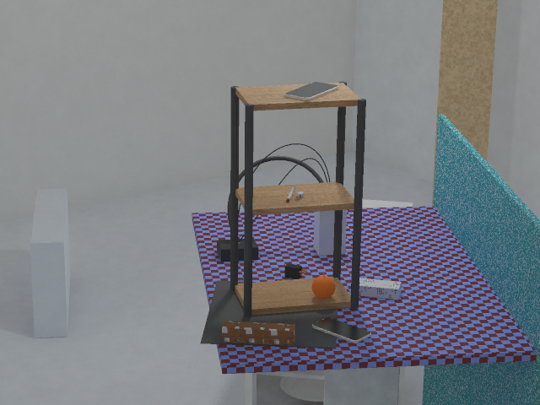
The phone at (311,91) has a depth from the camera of 3.52 m.
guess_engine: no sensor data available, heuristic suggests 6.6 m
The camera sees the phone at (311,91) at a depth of 3.52 m.
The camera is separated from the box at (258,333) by 3.43 m.
